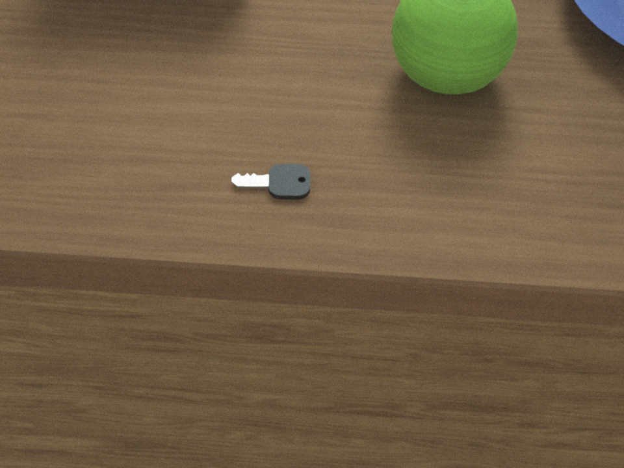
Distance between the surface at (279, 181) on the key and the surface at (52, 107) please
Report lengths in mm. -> 137
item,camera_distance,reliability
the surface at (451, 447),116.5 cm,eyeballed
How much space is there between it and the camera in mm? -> 1214
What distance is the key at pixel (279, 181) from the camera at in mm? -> 445
